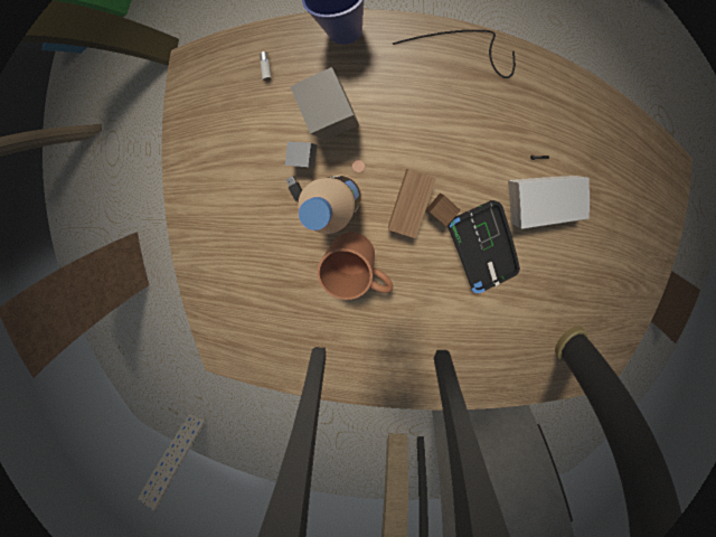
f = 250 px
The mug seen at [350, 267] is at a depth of 403 millimeters.
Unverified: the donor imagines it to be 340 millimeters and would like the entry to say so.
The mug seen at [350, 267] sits 403 millimeters from the camera.
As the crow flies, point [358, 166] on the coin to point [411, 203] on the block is 93 millimeters.
